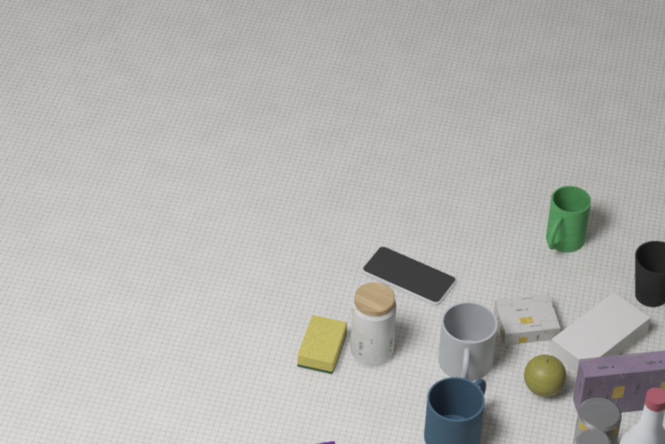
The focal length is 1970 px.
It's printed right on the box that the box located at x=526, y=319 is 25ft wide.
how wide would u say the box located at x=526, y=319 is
About 0.3ft, going by the photo. Is 25ft a typo?
